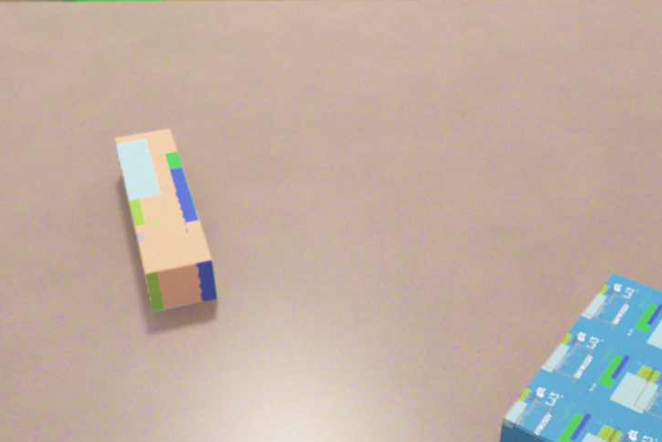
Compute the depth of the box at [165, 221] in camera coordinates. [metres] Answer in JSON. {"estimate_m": 0.724}
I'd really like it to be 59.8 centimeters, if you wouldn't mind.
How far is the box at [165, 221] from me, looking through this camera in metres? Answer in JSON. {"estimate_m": 0.724}
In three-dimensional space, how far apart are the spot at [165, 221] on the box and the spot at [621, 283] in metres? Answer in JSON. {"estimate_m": 0.342}
